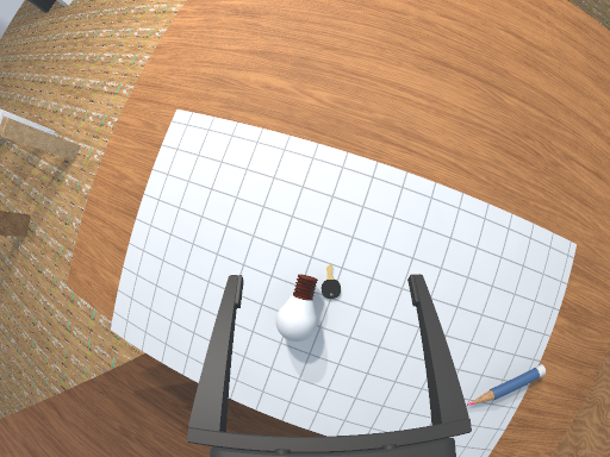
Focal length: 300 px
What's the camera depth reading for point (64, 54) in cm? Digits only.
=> 141.1
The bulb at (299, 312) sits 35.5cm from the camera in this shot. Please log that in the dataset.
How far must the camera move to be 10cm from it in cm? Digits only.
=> 25.5
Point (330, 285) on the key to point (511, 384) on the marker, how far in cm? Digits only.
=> 32.3
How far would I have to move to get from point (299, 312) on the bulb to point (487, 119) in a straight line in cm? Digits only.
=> 39.3
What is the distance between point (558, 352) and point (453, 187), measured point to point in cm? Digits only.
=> 33.5
